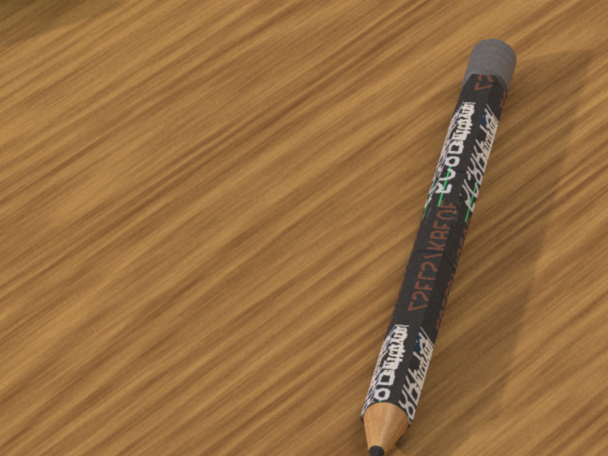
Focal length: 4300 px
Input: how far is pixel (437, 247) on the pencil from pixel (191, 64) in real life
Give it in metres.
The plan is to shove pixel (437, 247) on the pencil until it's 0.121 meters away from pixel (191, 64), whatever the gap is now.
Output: 0.102
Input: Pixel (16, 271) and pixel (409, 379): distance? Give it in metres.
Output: 0.094
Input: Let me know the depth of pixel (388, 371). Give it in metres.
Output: 0.806
